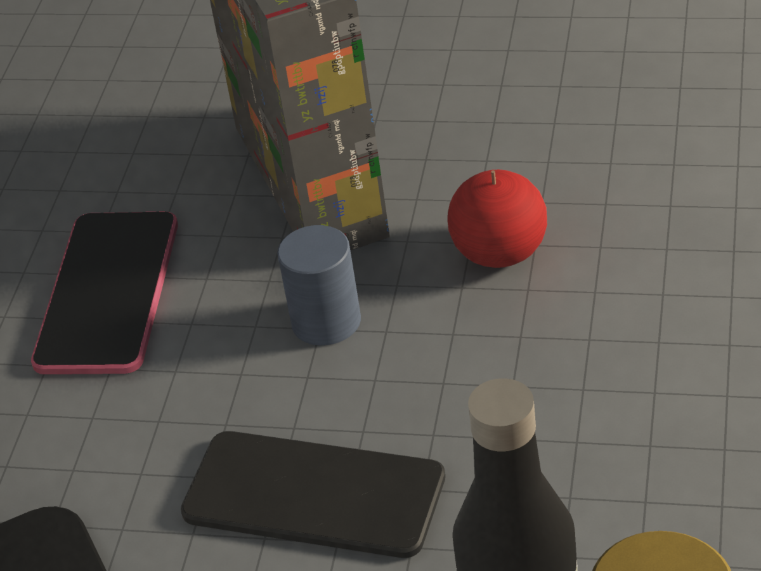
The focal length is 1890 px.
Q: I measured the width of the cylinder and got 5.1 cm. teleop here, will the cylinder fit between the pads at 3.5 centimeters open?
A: no
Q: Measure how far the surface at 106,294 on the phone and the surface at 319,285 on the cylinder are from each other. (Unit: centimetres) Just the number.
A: 19.1
